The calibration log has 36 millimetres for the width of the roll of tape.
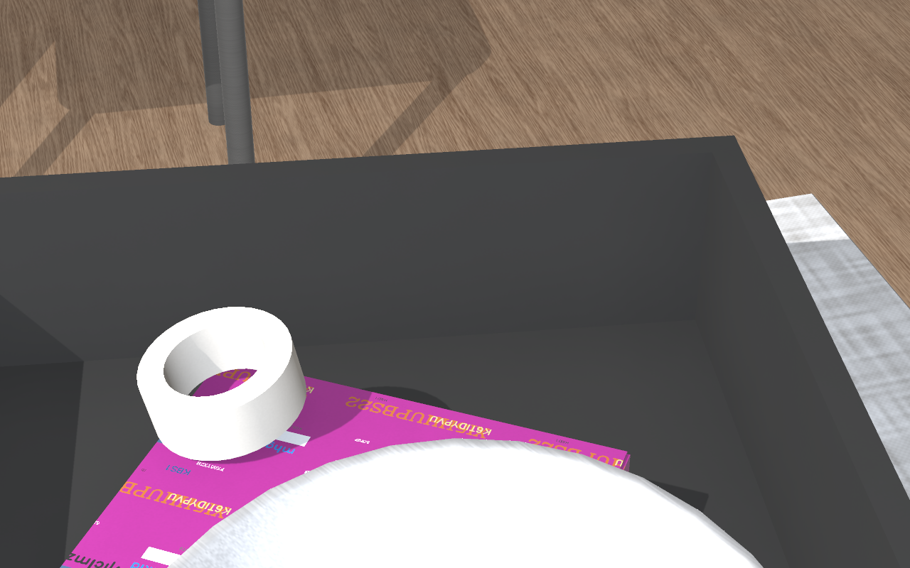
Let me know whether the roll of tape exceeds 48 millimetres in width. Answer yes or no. no
